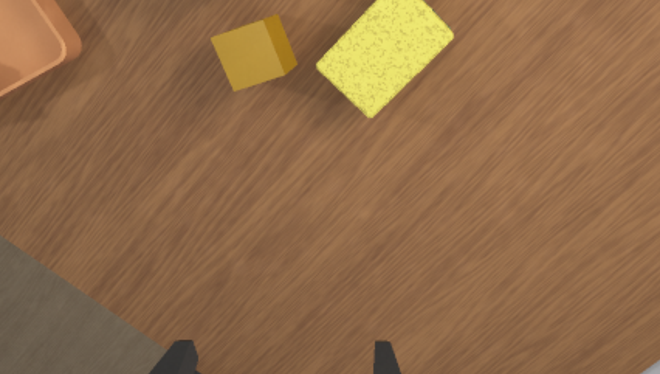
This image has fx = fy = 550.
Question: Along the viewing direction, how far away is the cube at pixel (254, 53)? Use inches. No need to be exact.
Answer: The z-distance from the camera to the cube at pixel (254, 53) is 15 inches.

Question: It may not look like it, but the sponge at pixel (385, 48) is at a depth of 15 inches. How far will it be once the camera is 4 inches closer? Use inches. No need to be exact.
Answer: That would be 11 inches.

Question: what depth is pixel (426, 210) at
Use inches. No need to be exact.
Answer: The depth of pixel (426, 210) is 18 inches.

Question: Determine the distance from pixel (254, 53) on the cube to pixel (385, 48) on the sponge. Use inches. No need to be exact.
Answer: The straight-line distance between pixel (254, 53) on the cube and pixel (385, 48) on the sponge is 4 inches.

